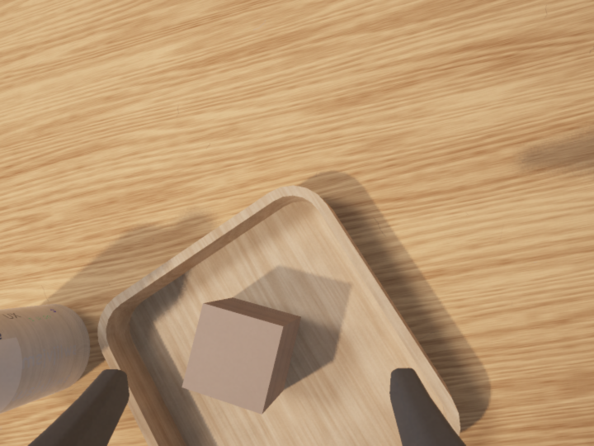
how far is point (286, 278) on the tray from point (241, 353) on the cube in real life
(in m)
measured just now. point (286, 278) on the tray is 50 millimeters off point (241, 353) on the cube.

0.05m

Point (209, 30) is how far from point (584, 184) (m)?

0.21m

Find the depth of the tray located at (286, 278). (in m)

0.234m

